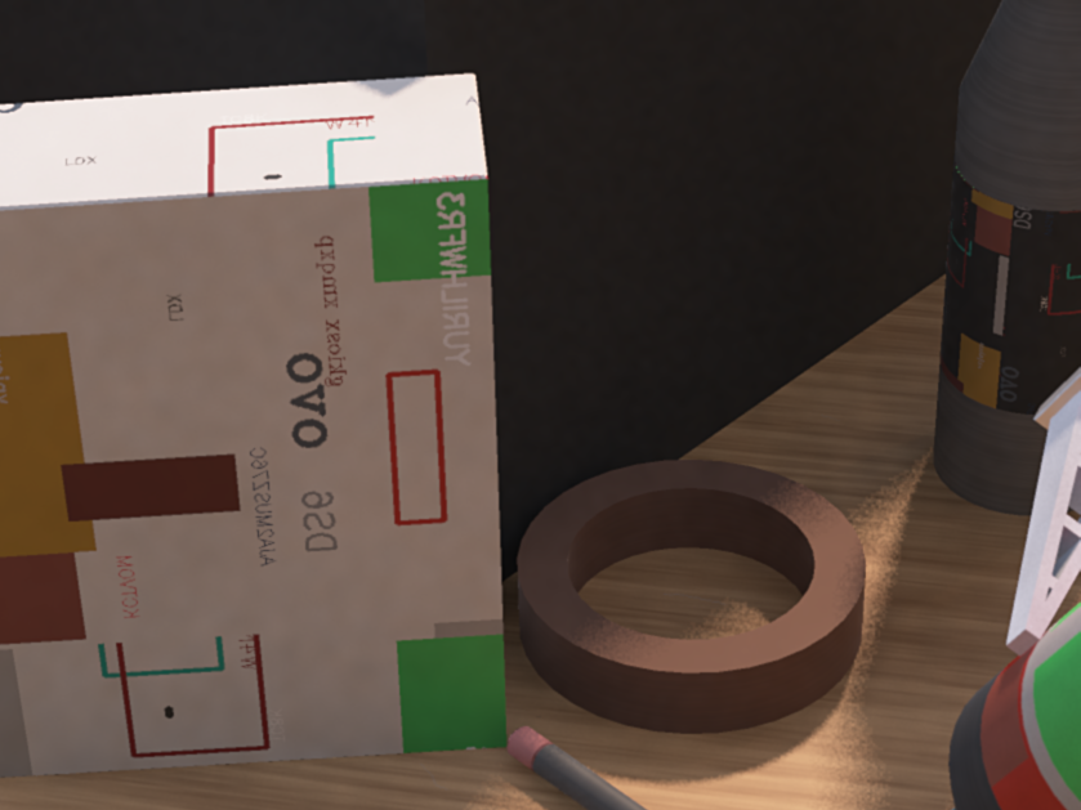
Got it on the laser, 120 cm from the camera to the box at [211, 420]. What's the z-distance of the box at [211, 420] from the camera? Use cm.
120 cm
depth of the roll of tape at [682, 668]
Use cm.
approximately 128.8 cm
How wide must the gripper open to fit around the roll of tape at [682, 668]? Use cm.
approximately 14.5 cm
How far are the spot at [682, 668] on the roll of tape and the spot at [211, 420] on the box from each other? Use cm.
approximately 23.2 cm
